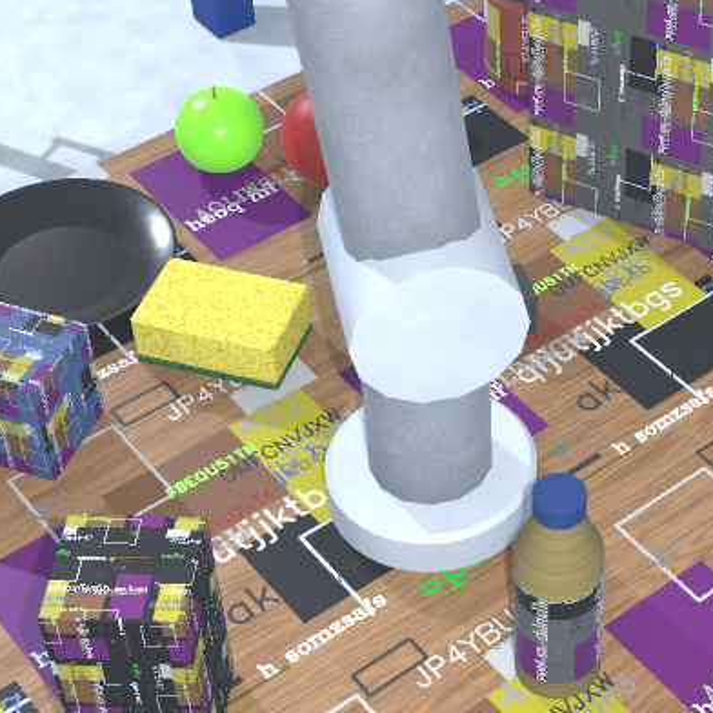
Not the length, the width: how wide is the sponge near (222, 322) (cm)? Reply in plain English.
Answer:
Roughly 7.6 cm.
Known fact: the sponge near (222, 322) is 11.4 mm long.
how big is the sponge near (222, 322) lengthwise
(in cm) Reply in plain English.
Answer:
Roughly 11.4 cm. The 11.4 mm figure must have the wrong number or unit.
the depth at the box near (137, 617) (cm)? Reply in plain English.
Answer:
98.2 cm.
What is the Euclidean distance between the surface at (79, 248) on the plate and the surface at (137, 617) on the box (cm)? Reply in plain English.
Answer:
The distance is about 47.6 cm.
